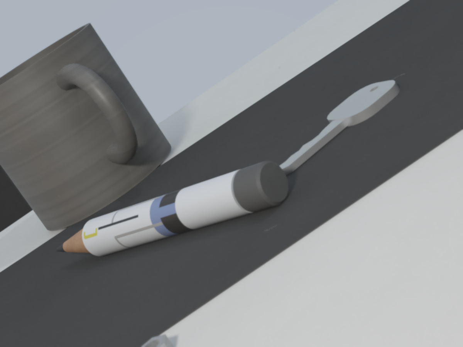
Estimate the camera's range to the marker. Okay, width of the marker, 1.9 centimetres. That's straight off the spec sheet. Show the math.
True span ≈ 1.9 cm (as stated)
Opposite edges: (165, 194), (178, 233)
Span in the image = √((178 - 165)² + (233 - 194)²) = 41 px
Focal length ≈ 960 px
Depth = focal length × true span / span in the image = 960 × 1.9 / 41 = 44.5 cm
